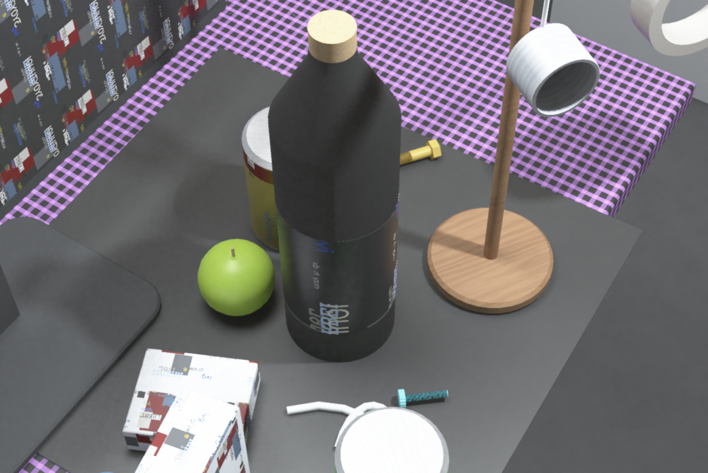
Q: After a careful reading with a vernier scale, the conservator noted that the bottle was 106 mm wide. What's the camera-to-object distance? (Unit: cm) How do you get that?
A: True size: about 10.6 cm, as given
Opposite edges: (274, 186), (399, 186)
Size in the image = 399 - 274 = 125 px
Focal length: about 1220 px
Distance from the camera = focal length * true size / size in the image = 1220 * 10.6 / 125 = 103.5 cm
